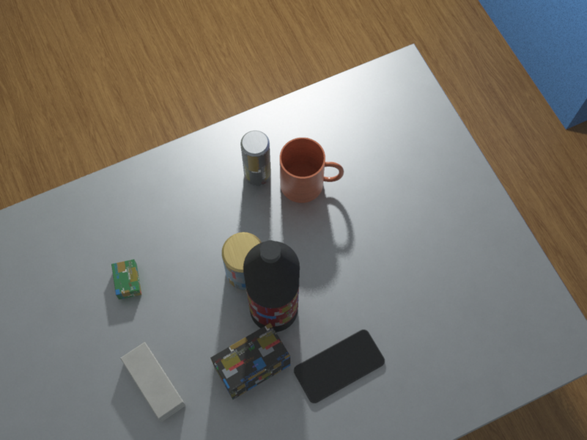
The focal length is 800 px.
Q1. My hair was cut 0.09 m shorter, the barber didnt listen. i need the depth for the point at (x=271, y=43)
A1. 2.44 m.

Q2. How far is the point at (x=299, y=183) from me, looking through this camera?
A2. 1.45 m.

